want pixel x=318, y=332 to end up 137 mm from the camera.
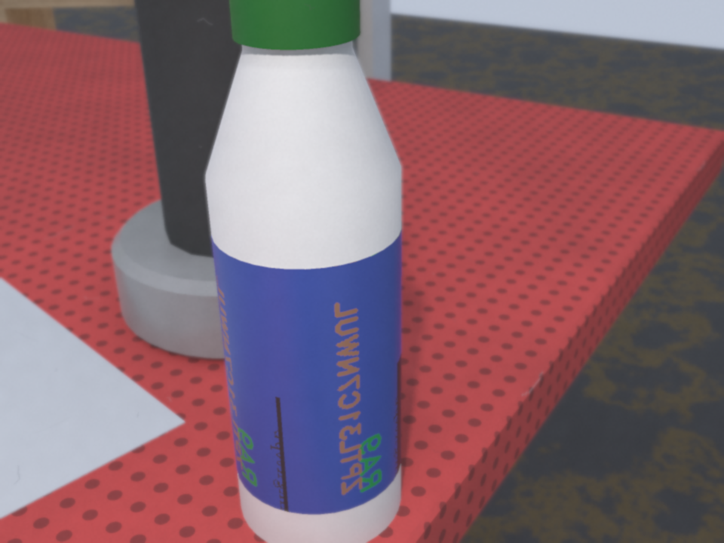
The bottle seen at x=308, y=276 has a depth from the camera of 205 mm.
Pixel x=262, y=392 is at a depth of 225 mm.
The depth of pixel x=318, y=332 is 213 mm.
